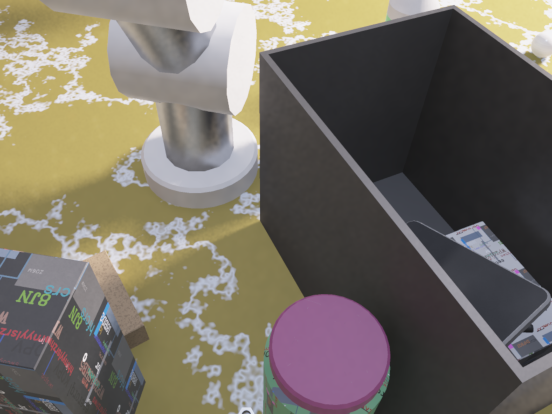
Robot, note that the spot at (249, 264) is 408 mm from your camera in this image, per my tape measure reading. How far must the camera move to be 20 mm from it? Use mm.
388 mm
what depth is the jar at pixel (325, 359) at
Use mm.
235 mm
